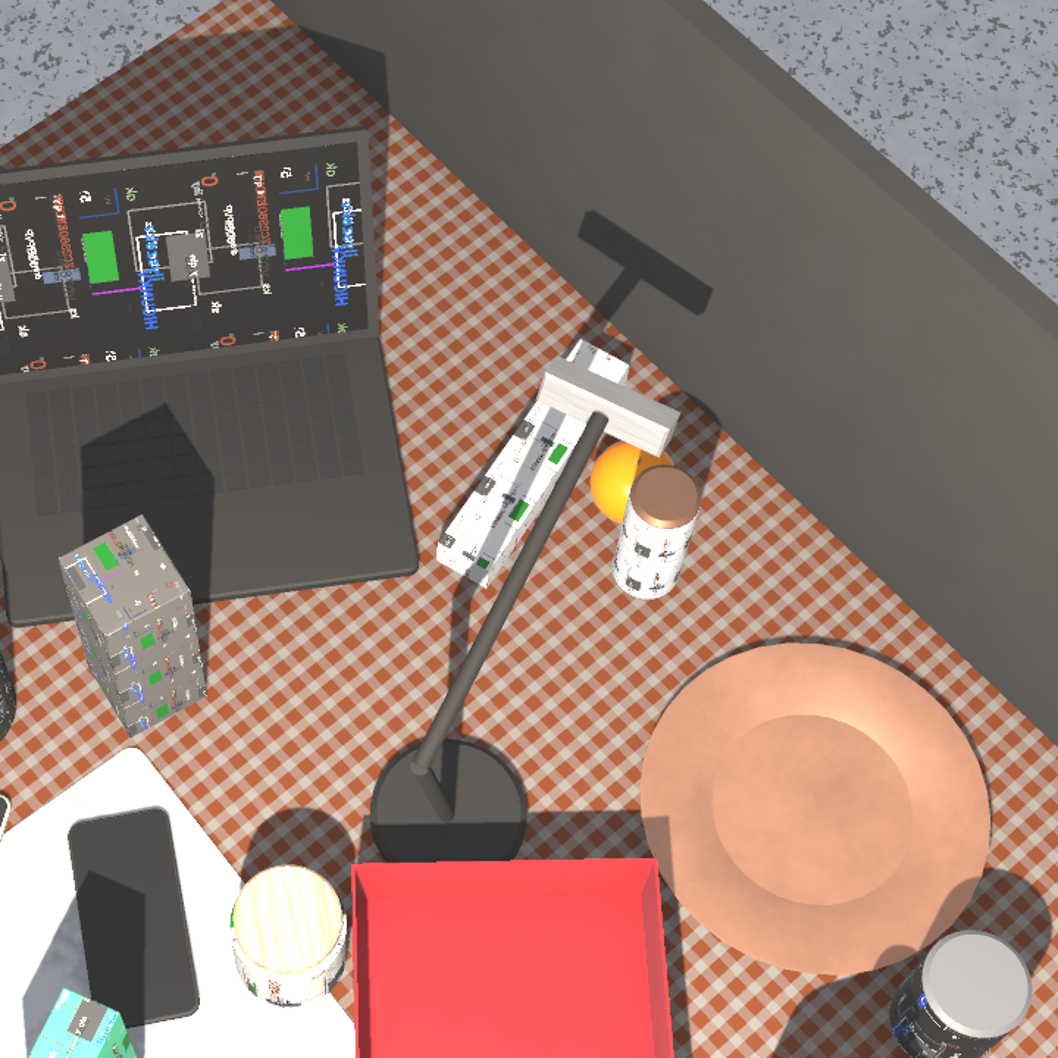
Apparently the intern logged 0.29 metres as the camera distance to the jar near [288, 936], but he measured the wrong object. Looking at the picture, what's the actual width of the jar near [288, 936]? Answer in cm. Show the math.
Depth ≈ 152.3 cm
Opposite edges: (231, 936), (346, 936)
Size in the image = 346 - 231 = 115 px
Focal length ≈ 2220 px
Real size = depth × size in the image / focal length = 152.3 × 115 / 2220 = 7.9 cm
